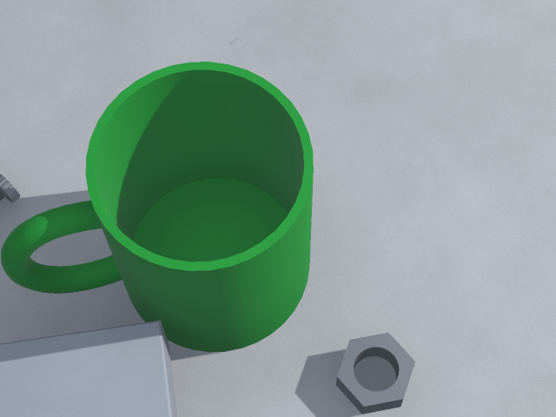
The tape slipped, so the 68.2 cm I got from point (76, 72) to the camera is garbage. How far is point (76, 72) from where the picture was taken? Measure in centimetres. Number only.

53.4

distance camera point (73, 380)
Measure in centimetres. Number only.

45

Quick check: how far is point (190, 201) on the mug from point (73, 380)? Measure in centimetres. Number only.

9.3

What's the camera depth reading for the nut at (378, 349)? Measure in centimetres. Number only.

48

